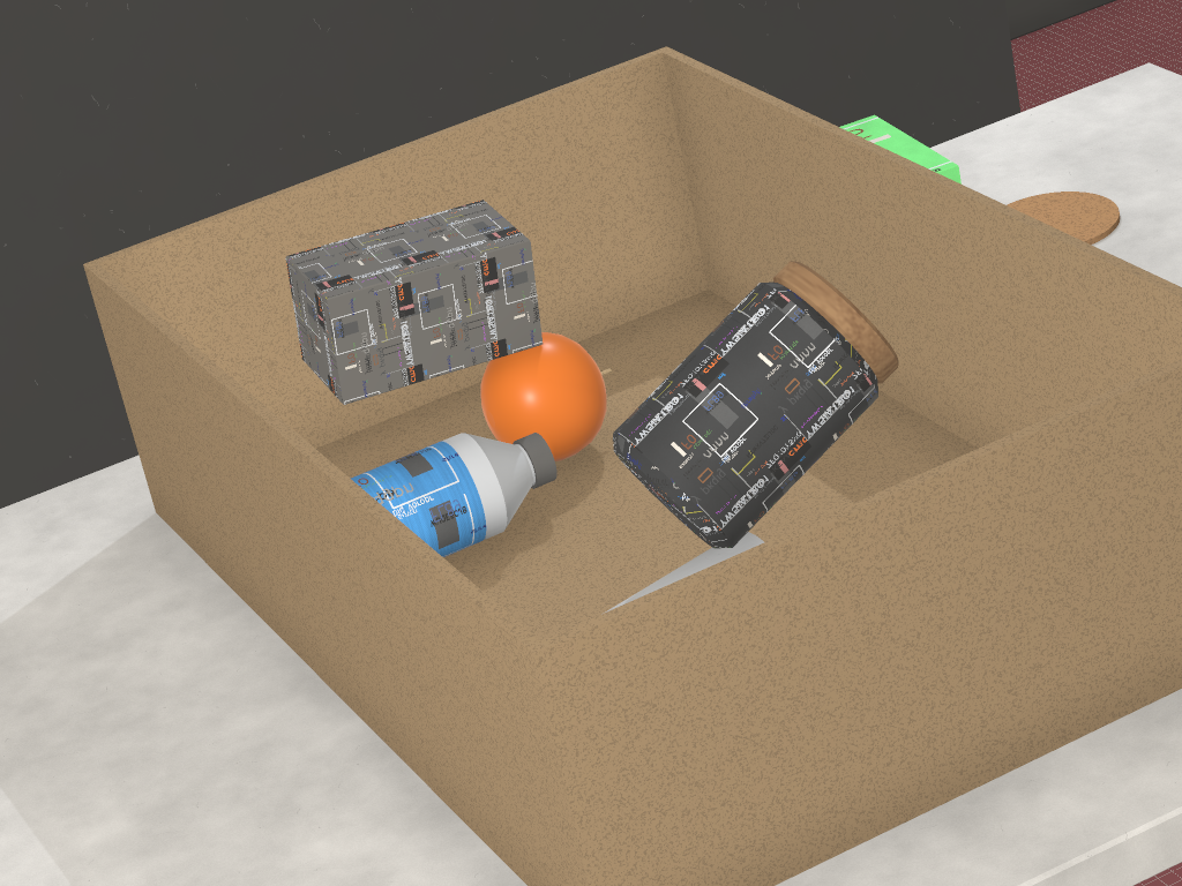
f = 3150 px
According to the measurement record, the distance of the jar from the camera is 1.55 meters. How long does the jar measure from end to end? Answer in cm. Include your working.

Depth = 155.0 cm (as stated)
Edge pixels: (661, 501), (853, 304)
Size in the image = sqrt((853 - 661)^2 + (501 - 304)^2) = 275 px
Physical size = depth * size in the image / focal length = 155.0 * 275 / 3150 = 13.5 cm
